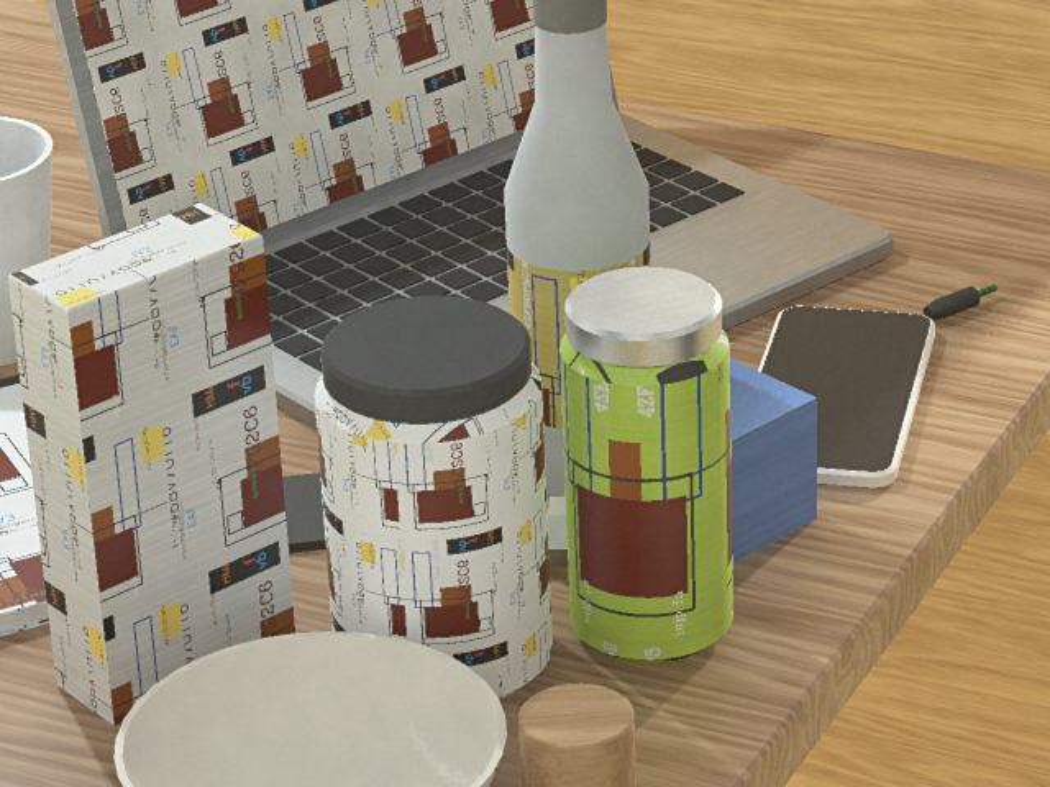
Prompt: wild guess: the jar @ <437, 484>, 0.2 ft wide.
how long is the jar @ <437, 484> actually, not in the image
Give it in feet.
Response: 0.4 ft

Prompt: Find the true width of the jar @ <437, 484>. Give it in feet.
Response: 0.3 ft

